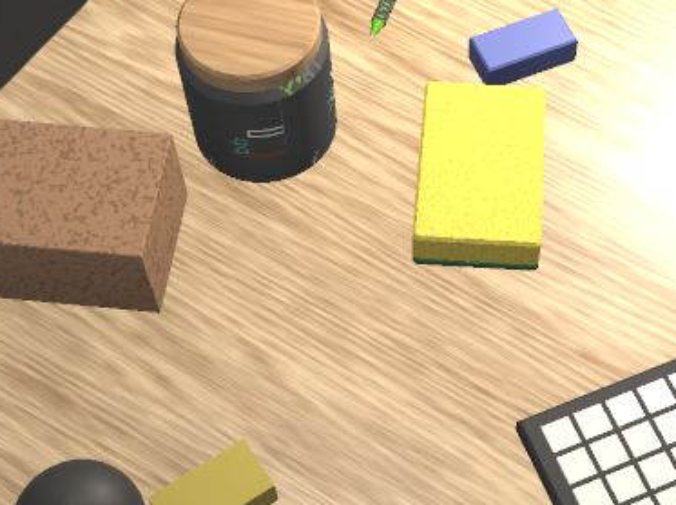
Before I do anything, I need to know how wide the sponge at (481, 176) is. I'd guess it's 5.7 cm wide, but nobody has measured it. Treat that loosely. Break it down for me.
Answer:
Distance: about 82.2 cm
Endpoints: (417, 172), (542, 179)
Size in pixels = sqrt((542 - 417)^2 + (179 - 172)^2) = 125 px
Focal length: about 1420 px
Real size = distance * size in pixels / focal length = 82.2 * 125 / 1420 = 7.2 cm
